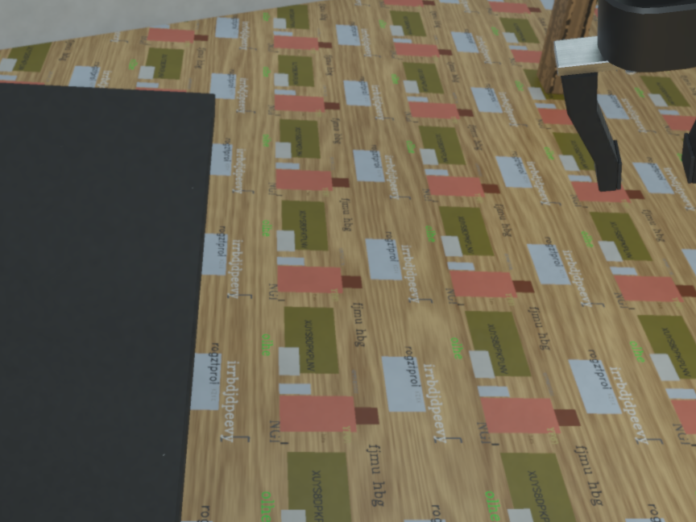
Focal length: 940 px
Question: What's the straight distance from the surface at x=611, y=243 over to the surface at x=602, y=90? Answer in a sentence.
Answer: Going straight from the surface at x=611, y=243 to the surface at x=602, y=90 covers 74 centimeters.

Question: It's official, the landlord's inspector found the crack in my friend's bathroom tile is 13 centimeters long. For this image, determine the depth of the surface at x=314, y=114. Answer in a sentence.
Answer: The surface at x=314, y=114 is at a depth of 235 centimeters.

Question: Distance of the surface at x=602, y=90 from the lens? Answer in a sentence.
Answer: In camera coordinates, the surface at x=602, y=90 has a depth of 261 centimeters.

